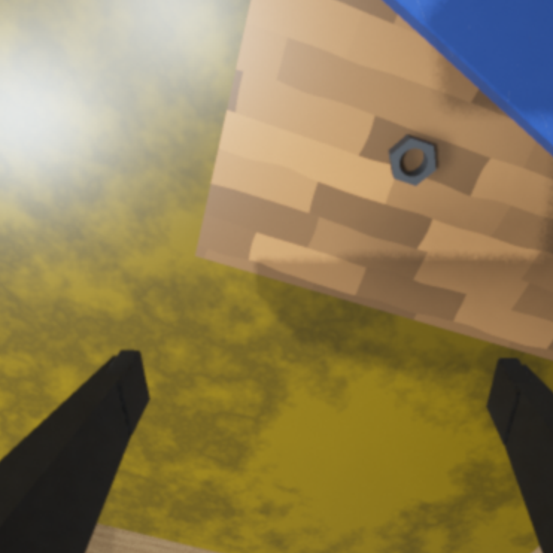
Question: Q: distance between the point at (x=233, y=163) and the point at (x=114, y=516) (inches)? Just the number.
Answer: 9.8

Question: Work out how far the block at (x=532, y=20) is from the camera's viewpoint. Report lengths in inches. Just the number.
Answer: 5.2

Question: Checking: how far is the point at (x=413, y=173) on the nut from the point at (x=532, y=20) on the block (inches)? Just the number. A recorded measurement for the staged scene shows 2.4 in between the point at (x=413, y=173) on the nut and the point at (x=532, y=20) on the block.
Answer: 2.4

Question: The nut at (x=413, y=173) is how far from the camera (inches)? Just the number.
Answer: 6.9

